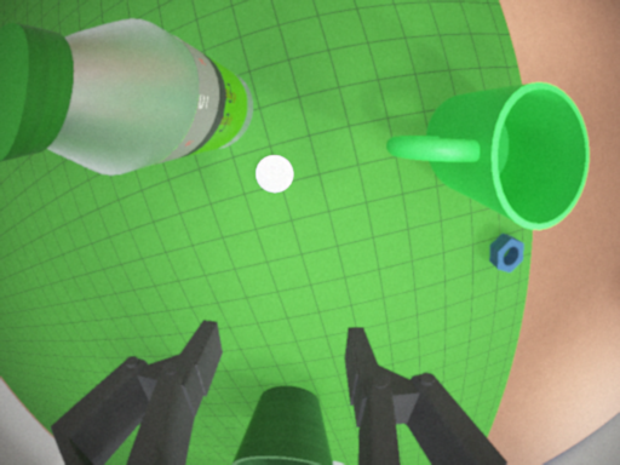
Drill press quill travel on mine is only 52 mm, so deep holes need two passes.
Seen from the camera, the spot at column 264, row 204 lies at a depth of 187 mm.
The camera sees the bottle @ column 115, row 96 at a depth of 53 mm.
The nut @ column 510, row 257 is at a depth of 192 mm.
